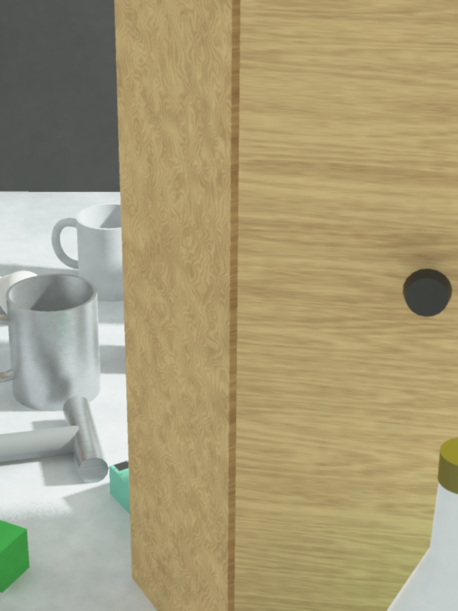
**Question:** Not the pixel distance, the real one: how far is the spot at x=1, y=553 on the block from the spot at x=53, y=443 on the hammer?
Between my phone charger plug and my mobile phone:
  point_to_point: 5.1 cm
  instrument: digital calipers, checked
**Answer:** 19.1 cm

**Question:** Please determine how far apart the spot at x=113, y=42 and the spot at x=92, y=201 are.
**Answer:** 20.7 cm

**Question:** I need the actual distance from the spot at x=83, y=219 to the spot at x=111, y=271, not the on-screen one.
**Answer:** 7.4 cm

